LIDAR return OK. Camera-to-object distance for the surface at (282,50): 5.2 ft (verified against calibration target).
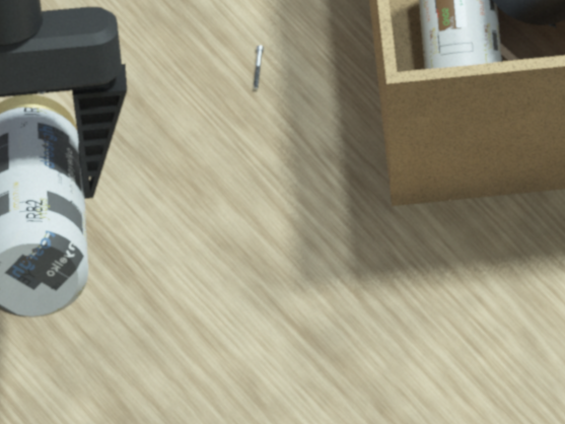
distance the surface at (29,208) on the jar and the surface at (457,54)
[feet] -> 0.9 ft
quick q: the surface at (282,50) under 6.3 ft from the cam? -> yep
